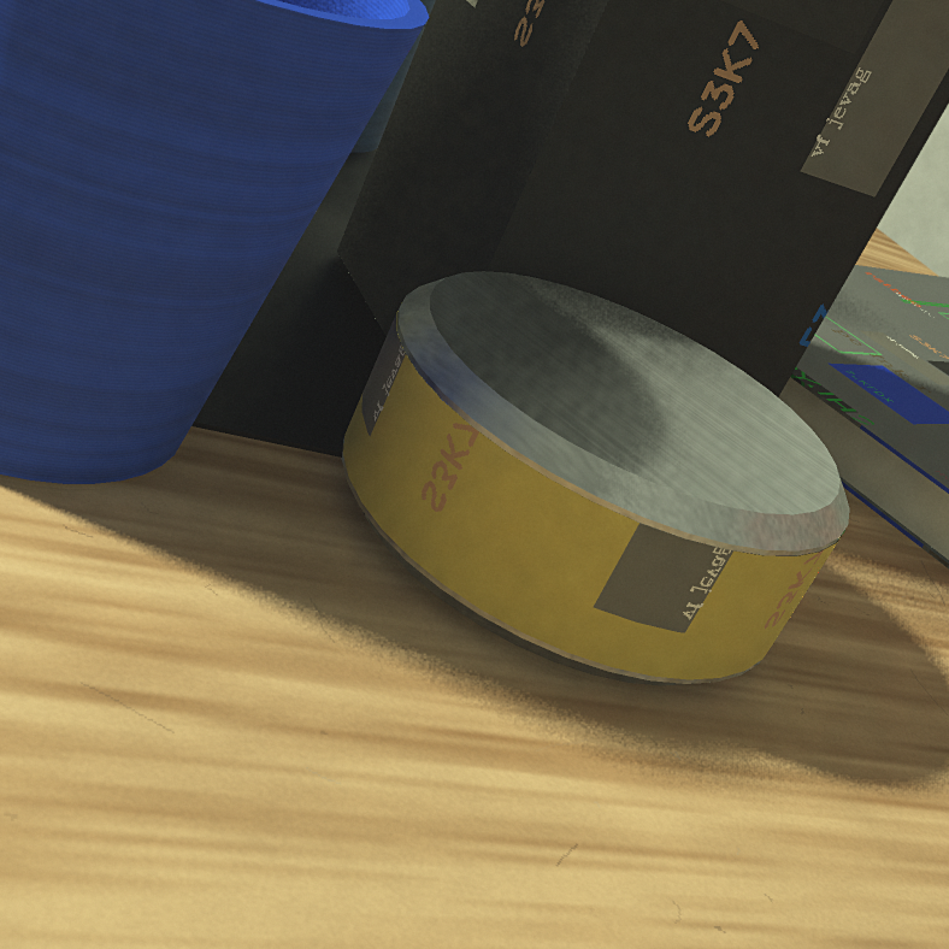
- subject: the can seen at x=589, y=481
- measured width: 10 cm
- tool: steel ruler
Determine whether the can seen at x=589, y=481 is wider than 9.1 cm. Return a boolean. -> True
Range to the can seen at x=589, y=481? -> 26.1 cm
